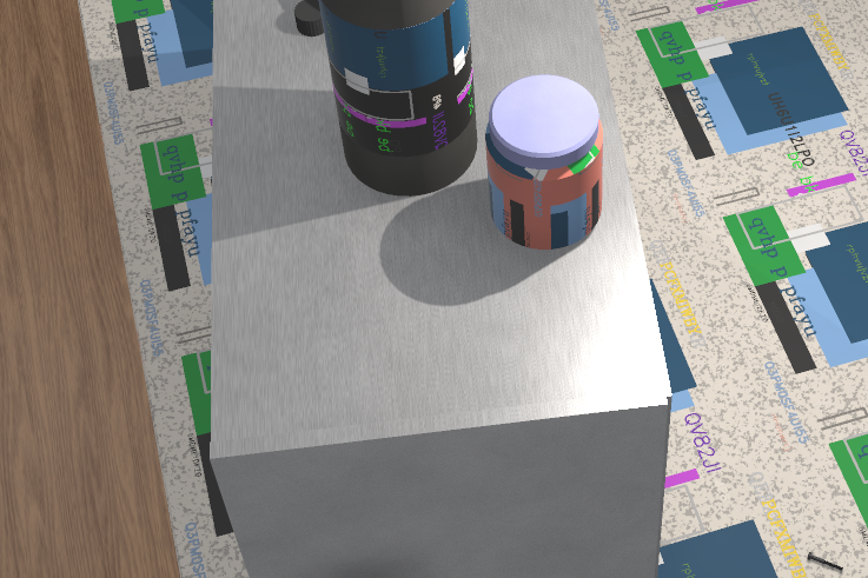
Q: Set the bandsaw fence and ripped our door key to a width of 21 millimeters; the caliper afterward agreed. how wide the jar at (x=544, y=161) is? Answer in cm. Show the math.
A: Depth ≈ 101.5 cm
Edges: (486, 162), (602, 162)
Span in the image = 602 - 486 = 116 px
Focal length ≈ 1690 px
Actual span = depth * span in the image / focal length = 101.5 * 116 / 1690 = 7.0 cm
